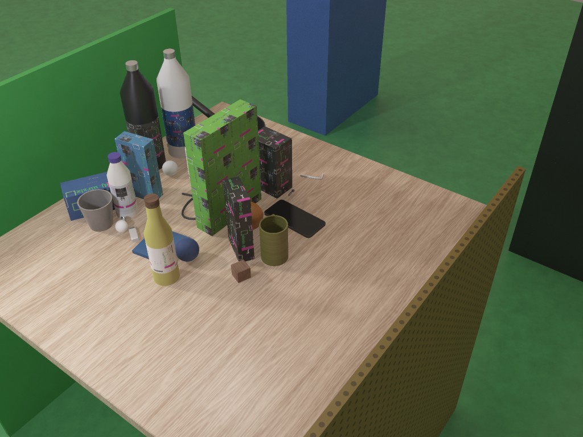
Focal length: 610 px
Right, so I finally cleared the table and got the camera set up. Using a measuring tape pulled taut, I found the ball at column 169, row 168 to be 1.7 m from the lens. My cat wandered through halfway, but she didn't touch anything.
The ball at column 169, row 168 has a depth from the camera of 1.7 m.
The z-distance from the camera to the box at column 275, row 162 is 1.6 m.
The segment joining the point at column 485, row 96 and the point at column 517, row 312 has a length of 1.8 m.
